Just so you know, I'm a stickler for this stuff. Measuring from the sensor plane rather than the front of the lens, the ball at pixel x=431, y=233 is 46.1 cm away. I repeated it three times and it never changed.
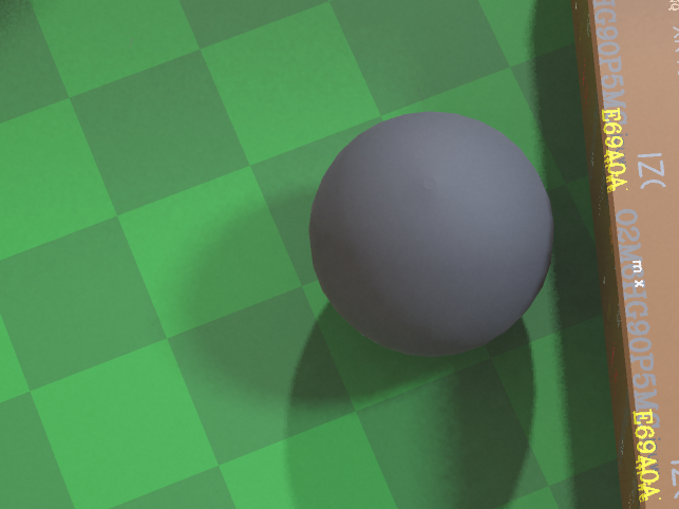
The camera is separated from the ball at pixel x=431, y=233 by 46.1 cm.
